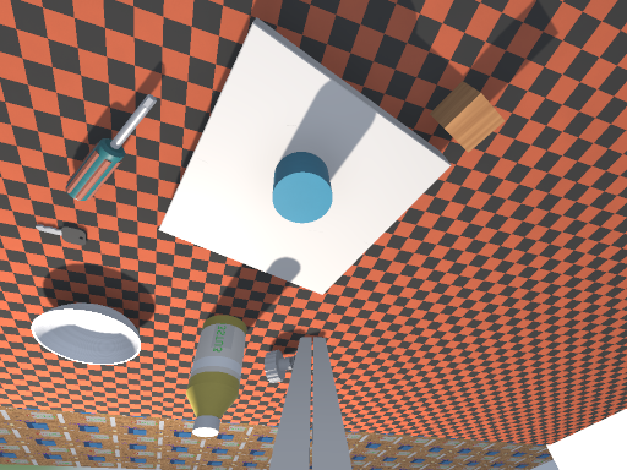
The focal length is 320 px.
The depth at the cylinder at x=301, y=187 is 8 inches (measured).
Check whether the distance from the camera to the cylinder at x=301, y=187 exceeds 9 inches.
no
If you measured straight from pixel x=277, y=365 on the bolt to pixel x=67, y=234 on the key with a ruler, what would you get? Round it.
10 inches
